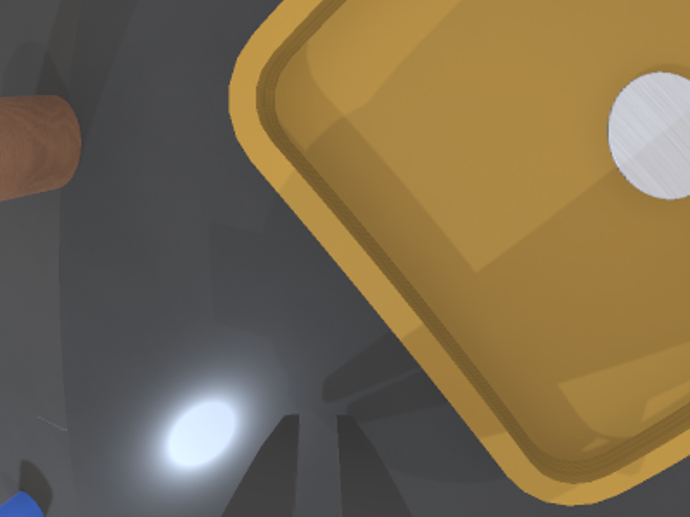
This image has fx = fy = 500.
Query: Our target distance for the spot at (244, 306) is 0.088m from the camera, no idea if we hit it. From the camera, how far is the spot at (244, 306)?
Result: 0.131m
